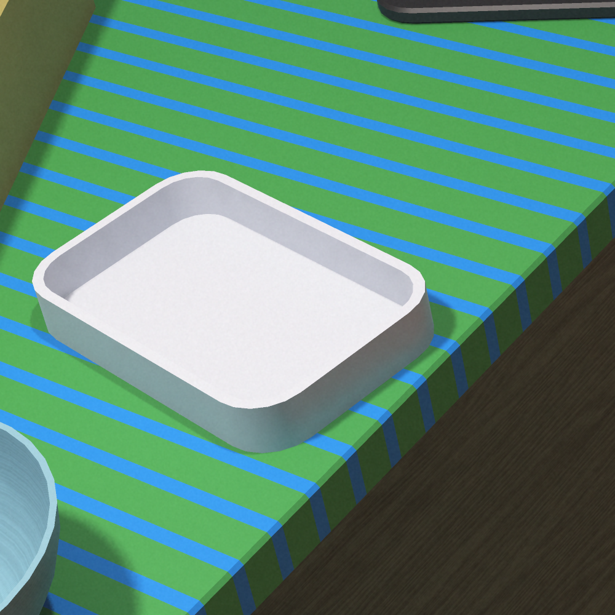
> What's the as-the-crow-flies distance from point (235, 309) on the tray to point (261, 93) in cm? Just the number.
19.4
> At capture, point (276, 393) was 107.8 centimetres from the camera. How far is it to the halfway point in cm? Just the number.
53.9
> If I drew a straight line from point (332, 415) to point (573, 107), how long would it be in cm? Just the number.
25.4
